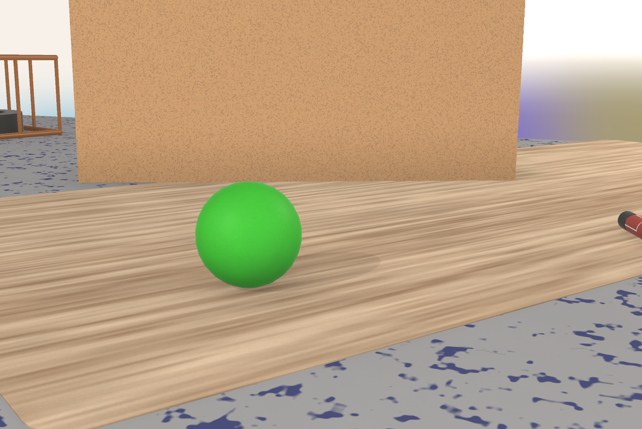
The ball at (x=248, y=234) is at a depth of 27.1cm.
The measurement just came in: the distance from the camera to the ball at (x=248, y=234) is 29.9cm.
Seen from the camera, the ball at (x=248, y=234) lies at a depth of 29.9cm.
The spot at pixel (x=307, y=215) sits 47cm from the camera.
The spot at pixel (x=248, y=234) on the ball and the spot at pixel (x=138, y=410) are 10.1cm apart.
